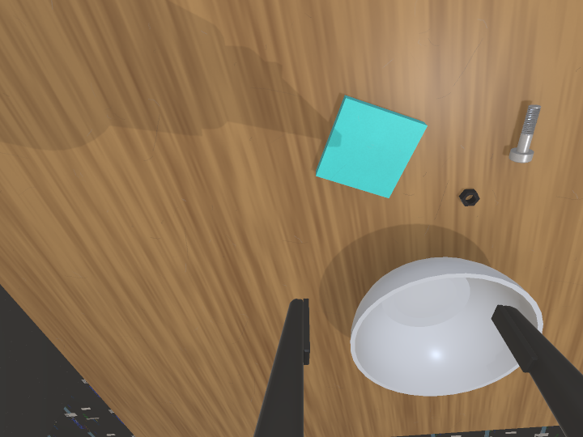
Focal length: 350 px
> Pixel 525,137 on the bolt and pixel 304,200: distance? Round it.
0.13 metres
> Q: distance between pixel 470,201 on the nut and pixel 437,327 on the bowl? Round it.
0.11 metres
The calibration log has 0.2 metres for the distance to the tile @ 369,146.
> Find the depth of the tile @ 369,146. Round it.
0.2 metres
